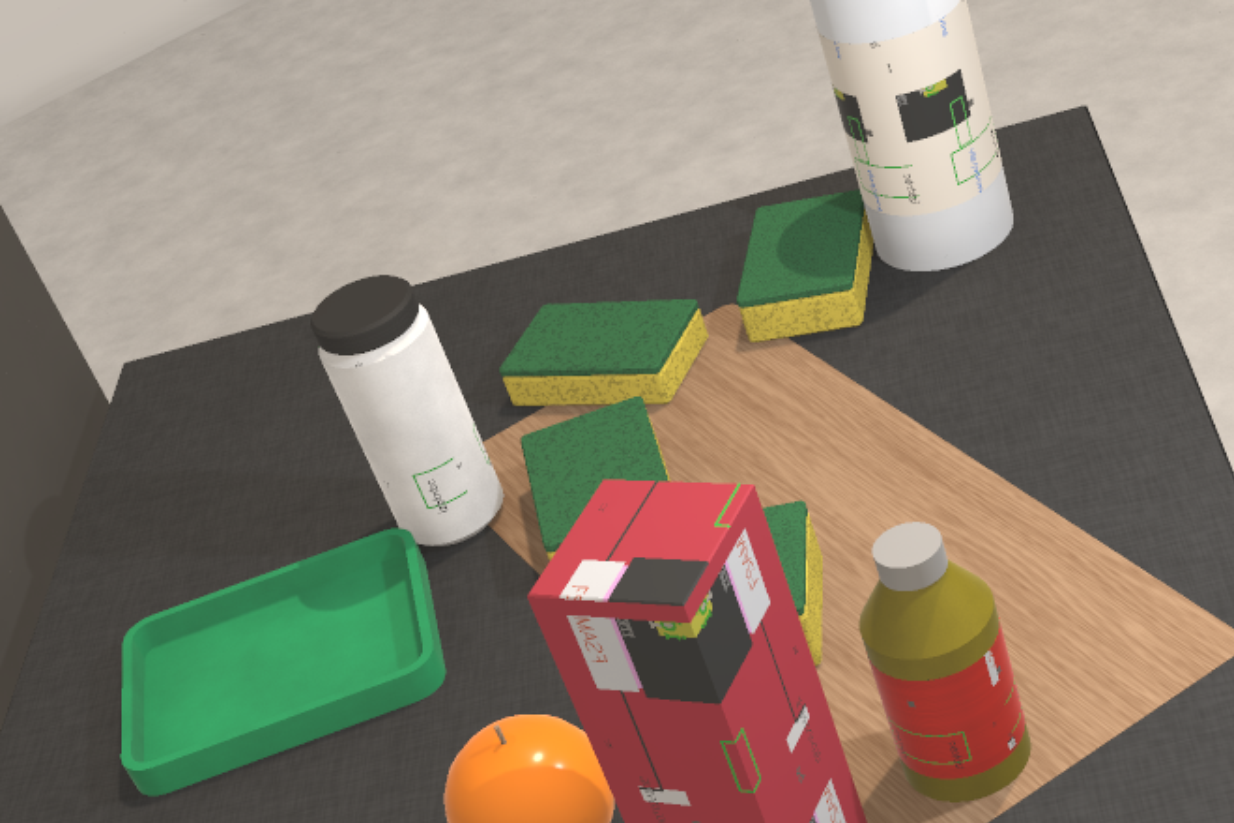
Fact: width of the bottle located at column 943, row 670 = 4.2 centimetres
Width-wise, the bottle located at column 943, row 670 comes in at 4.2 centimetres.
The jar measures 4.3 centimetres across.
